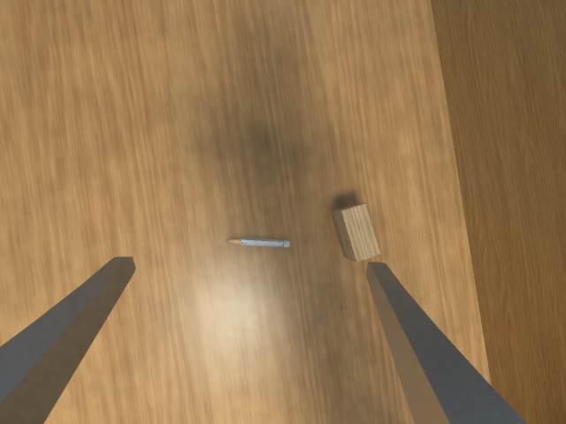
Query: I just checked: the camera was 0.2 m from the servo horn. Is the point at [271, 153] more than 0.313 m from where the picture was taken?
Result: Yes
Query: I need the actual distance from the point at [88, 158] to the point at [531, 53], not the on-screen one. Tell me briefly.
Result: The point at [88, 158] and the point at [531, 53] are 1.663 m apart.
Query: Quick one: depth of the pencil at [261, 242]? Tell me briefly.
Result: The depth of the pencil at [261, 242] is 0.384 m.
